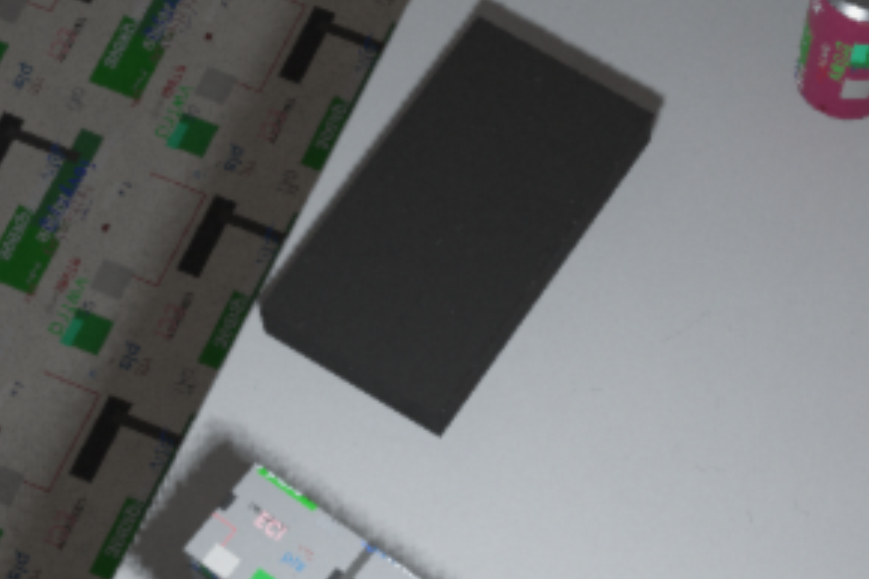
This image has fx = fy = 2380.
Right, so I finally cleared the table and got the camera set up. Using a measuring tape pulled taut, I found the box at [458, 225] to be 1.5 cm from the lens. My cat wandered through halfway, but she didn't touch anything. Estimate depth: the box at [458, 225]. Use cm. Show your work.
1.5 cm can't be right, so I'll go by the picture.
True span ≈ 24.7 cm
Edges: (343, 381), (566, 67)
Span in the image = √((566 − 343)² + (381 − 67)²) = 385 px
Distance = focal length × true span ÷ span in the image = 2380 × 24.7 ÷ 385 = 152.7 cm
